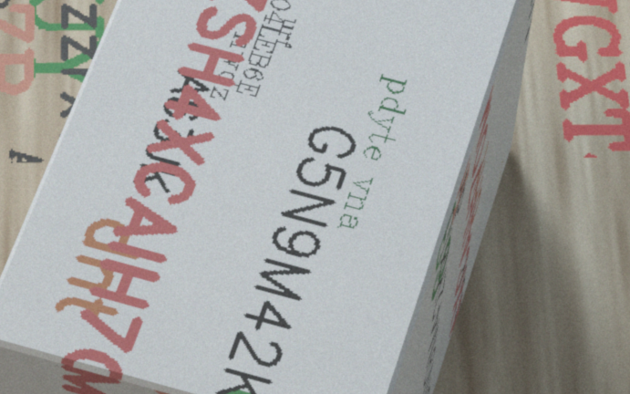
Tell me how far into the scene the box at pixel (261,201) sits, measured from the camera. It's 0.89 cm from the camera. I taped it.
That 0.89 cm doesn't fit this picture. I'd estimate 51.4 cm.
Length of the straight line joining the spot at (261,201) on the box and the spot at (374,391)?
About 4.1 cm.
